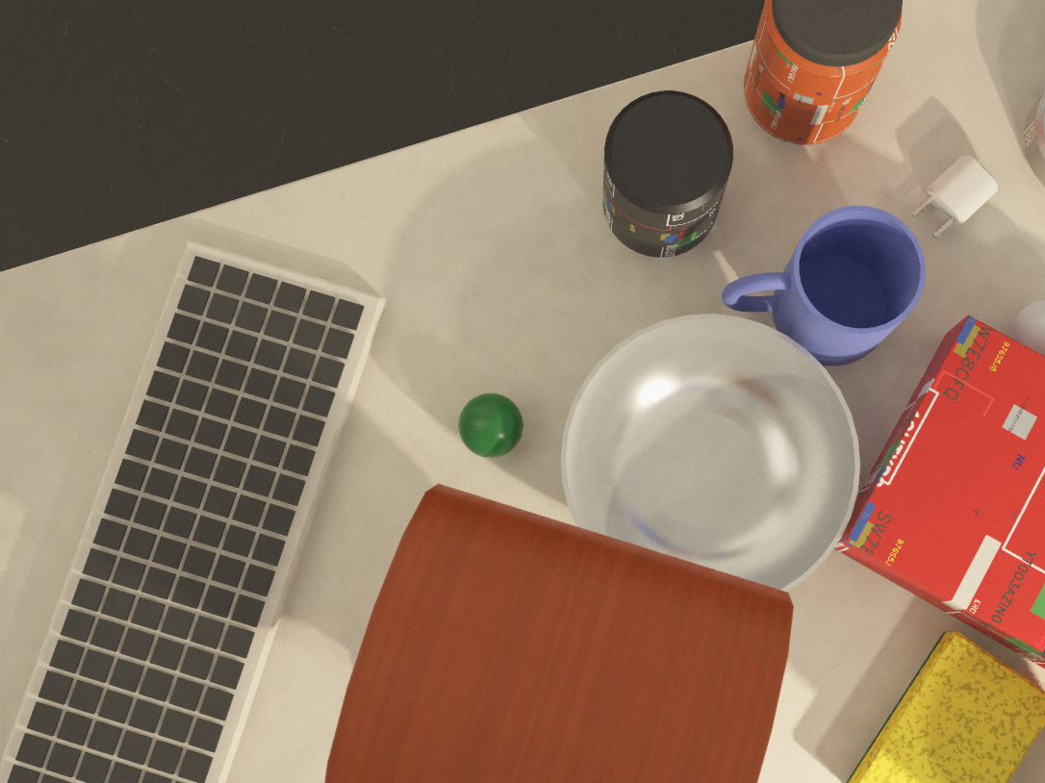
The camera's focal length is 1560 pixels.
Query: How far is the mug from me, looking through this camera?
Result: about 98.1 centimetres
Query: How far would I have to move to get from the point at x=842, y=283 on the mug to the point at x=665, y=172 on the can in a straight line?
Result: about 16.3 centimetres
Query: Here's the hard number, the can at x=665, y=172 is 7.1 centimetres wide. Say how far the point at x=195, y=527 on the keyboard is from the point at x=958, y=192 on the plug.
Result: about 51.3 centimetres
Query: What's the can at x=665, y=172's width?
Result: 7.1 centimetres
